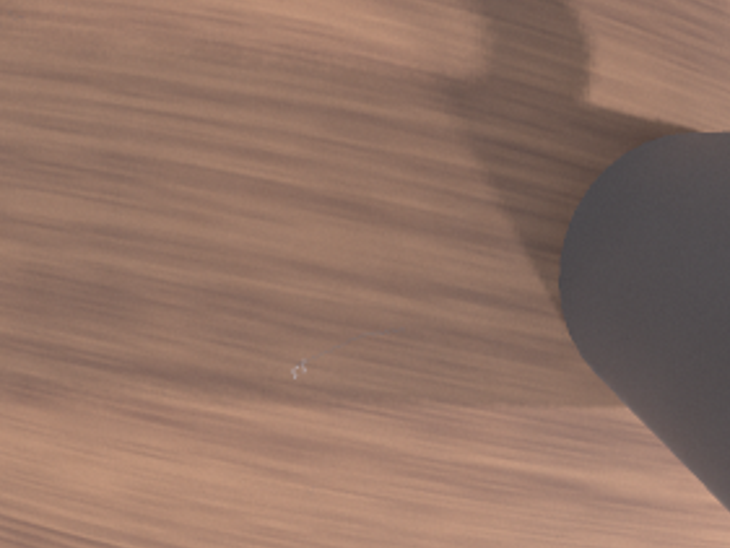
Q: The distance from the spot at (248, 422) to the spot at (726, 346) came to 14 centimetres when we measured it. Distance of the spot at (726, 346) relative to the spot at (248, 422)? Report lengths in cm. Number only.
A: 14
